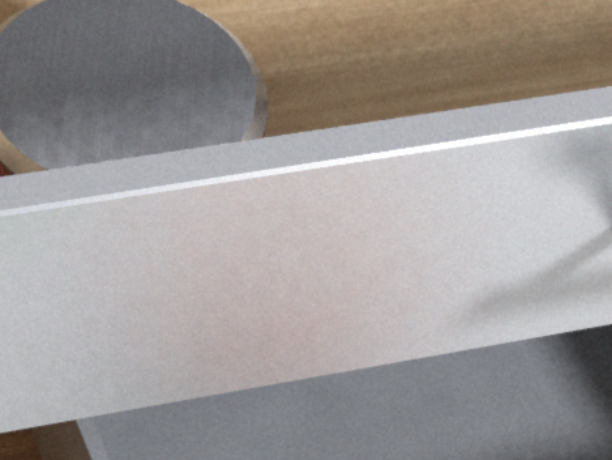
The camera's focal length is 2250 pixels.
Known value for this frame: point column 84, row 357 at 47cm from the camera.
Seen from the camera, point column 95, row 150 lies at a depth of 49.8cm.
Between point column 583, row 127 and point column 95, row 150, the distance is 10.9cm.
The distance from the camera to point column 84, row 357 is 47cm.
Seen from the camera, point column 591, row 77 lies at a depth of 57.5cm.
